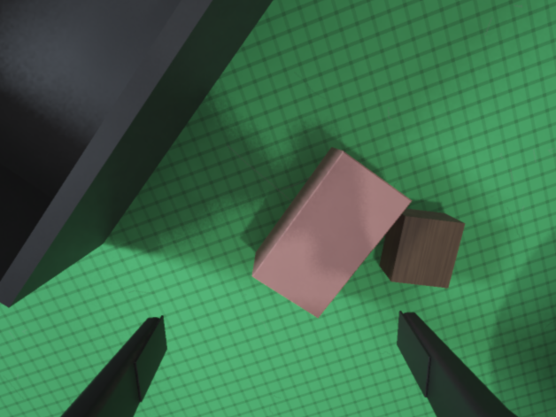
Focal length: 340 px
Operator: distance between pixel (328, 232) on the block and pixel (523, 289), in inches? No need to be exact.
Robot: 5 inches.
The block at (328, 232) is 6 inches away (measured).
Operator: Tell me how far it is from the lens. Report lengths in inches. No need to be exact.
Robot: 6 inches.
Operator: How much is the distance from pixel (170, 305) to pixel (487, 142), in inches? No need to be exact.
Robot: 8 inches.
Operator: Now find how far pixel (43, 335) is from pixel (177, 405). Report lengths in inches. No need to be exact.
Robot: 4 inches.
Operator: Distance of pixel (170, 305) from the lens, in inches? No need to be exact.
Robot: 8 inches.
